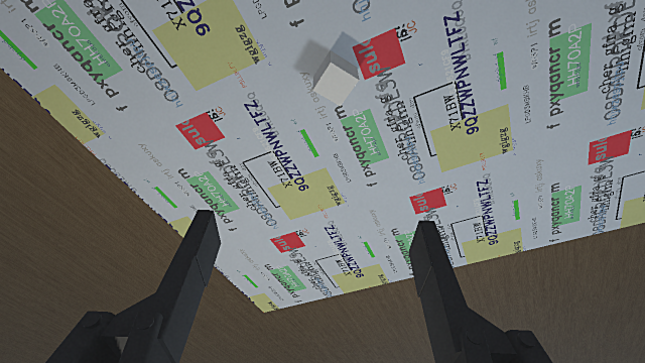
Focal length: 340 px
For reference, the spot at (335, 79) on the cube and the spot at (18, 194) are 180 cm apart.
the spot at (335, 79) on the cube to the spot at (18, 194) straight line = 180 cm
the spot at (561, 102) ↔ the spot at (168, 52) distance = 44.8 cm
